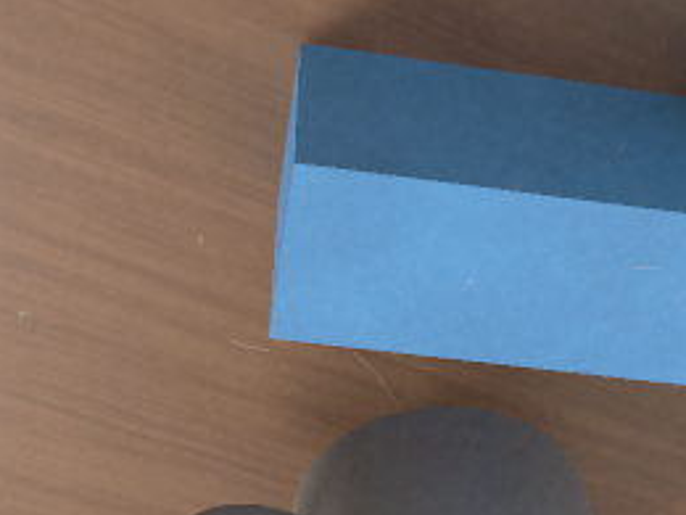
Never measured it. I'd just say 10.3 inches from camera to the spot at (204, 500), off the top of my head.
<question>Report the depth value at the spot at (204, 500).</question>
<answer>12 inches.</answer>
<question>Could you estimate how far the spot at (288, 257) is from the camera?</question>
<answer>7.9 inches.</answer>
